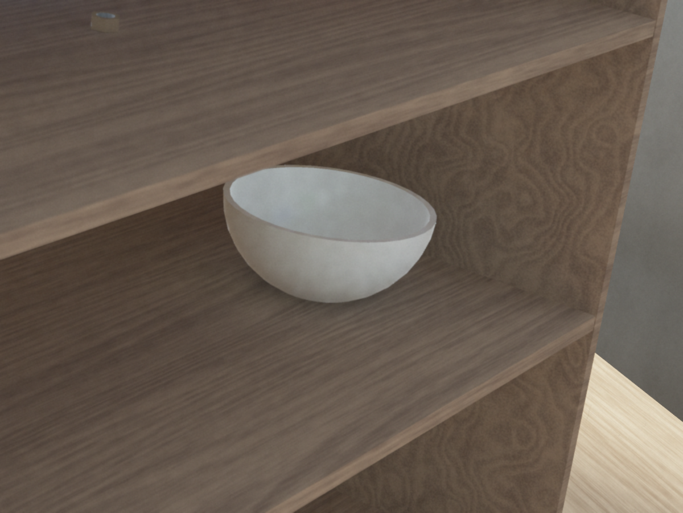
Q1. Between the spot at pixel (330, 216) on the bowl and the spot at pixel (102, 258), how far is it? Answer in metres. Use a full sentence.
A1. As the crow flies, the spot at pixel (330, 216) on the bowl to the spot at pixel (102, 258) is 0.11 m.

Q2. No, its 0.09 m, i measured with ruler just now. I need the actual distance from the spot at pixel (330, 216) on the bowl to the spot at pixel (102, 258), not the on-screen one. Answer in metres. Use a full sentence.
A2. The segment joining the spot at pixel (330, 216) on the bowl and the spot at pixel (102, 258) has a length of 0.09 m.

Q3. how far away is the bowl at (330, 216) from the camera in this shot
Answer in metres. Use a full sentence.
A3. The z-distance from the camera to the bowl at (330, 216) is 0.74 m.

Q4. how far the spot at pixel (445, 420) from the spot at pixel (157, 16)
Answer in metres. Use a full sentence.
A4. As the crow flies, the spot at pixel (445, 420) to the spot at pixel (157, 16) is 0.25 m.

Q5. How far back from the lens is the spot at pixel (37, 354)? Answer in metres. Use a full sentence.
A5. In camera coordinates, the spot at pixel (37, 354) has a depth of 0.62 m.

